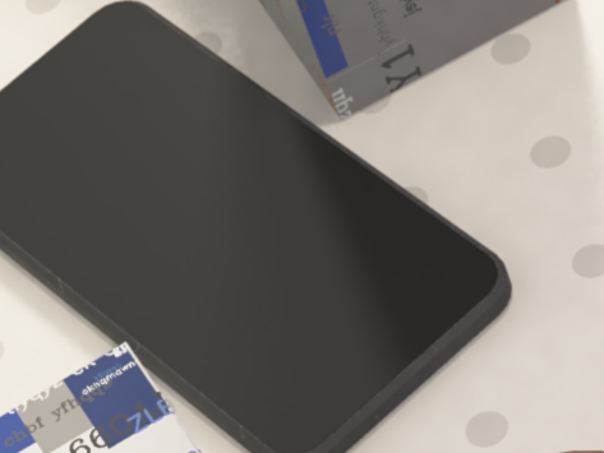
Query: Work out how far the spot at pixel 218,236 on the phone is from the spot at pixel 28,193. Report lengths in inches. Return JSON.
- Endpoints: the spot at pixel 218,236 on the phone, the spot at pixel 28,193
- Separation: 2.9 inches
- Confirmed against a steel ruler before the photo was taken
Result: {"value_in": 2.9}
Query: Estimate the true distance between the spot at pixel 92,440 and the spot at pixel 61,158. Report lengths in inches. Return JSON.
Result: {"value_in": 8.2}
